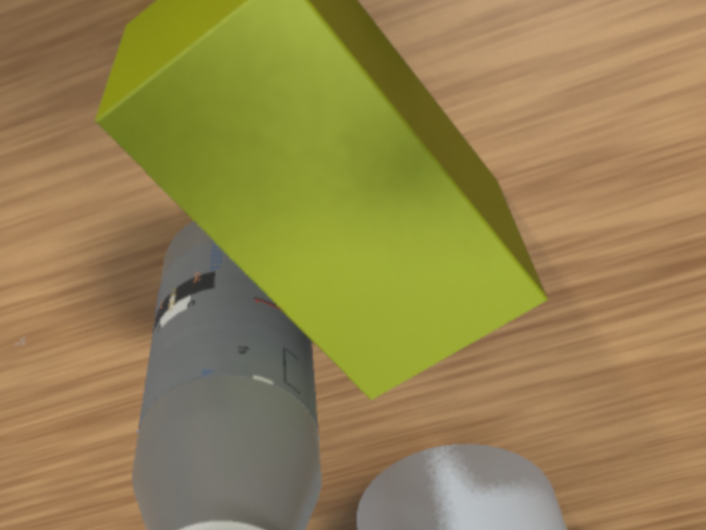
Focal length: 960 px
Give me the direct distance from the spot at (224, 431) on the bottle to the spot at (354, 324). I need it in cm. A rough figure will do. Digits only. 4
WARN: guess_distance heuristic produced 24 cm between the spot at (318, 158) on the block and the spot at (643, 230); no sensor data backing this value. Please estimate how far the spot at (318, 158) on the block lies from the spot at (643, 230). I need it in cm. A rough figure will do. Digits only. 13
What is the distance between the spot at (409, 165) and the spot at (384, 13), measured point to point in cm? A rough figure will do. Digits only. 6
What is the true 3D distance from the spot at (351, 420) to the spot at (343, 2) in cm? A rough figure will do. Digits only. 15
